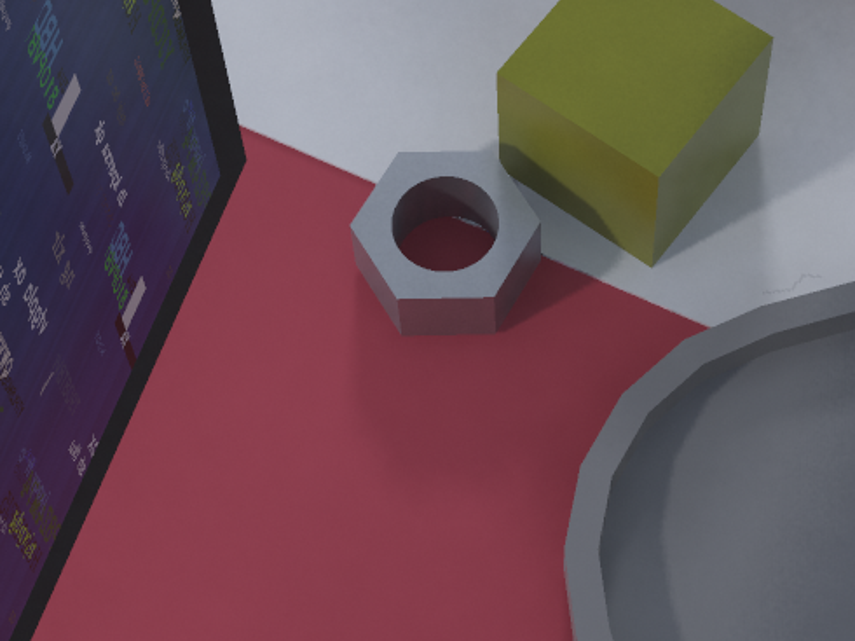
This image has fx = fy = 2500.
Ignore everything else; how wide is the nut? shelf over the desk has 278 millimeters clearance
36 millimeters
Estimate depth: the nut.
496 millimeters
